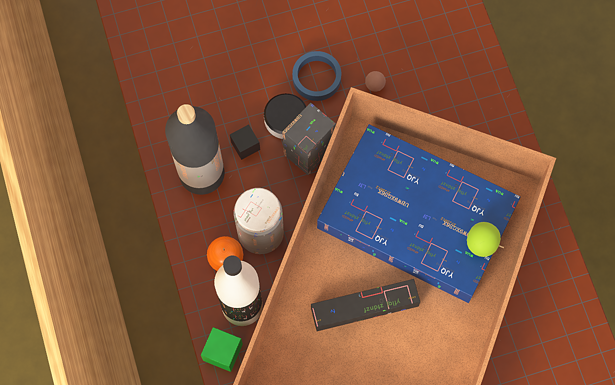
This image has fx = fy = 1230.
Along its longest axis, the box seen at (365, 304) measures 0.2 m.
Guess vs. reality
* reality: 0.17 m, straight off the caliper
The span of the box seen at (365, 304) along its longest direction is 0.17 m.
